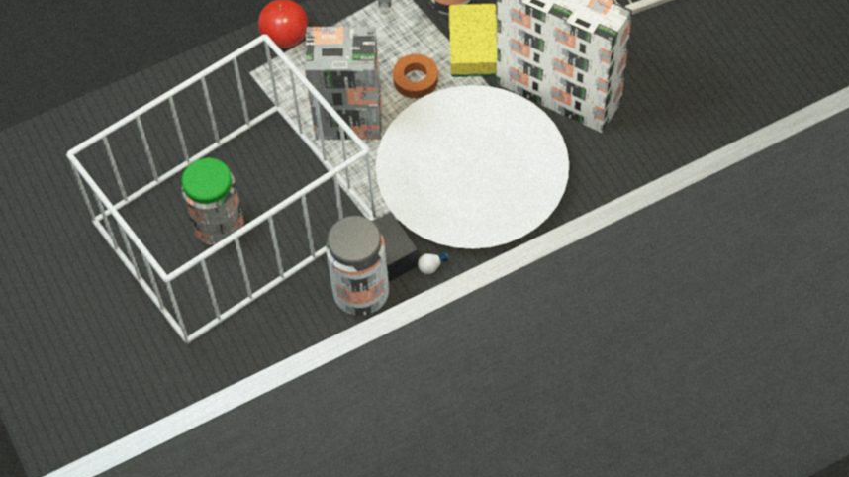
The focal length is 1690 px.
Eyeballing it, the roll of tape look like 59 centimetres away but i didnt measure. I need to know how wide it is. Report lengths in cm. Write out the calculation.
Distance from the camera ≈ 233.2 cm
Edge pixels: (393, 76), (437, 76)
Size in pixels = 437 − 393 = 44 px
Real size = distance from the camera × size in pixels / focal length = 233.2 × 44 / 1690 = 6.1 cm
